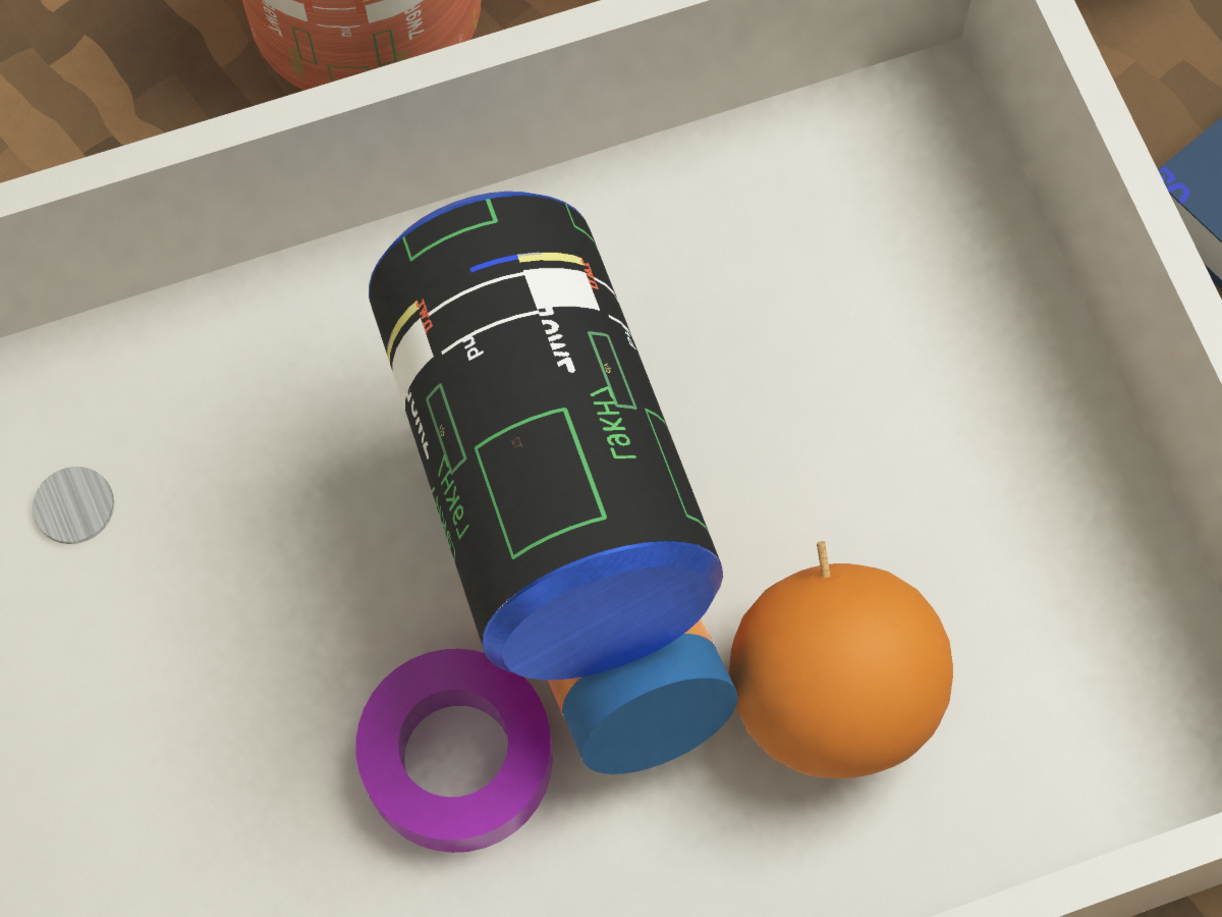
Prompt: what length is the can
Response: 13.3 centimeters.

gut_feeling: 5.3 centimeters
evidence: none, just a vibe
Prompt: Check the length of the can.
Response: 13.3 centimeters.

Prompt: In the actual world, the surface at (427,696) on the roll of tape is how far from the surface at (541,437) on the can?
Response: 11.8 centimeters.

